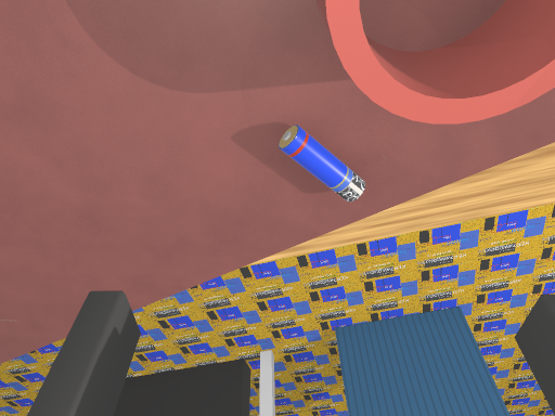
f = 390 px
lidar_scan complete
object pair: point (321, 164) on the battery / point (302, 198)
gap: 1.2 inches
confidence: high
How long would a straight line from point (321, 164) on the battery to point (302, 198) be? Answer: 1.2 inches
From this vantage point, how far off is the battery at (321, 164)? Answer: 6.3 inches
